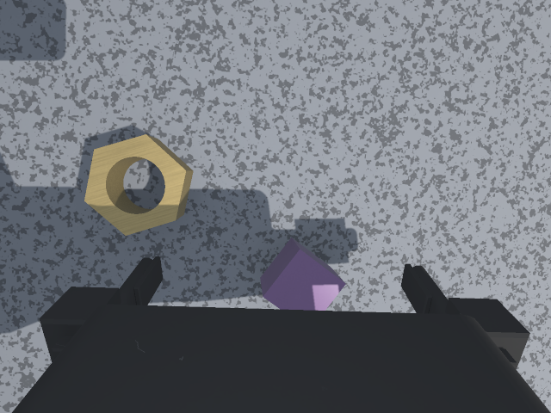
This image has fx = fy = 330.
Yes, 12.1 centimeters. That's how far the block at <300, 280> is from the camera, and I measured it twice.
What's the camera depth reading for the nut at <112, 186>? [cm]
12.2
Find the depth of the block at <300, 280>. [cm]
12.1
